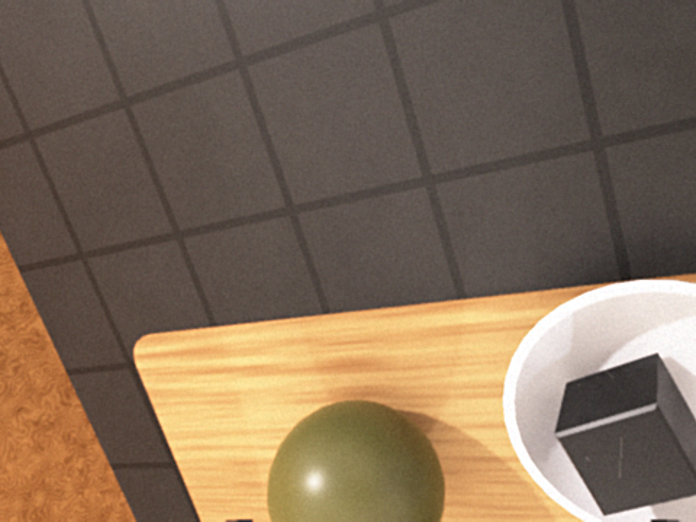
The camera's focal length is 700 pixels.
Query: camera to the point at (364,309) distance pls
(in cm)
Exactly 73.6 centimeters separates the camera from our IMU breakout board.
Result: About 25.4 cm
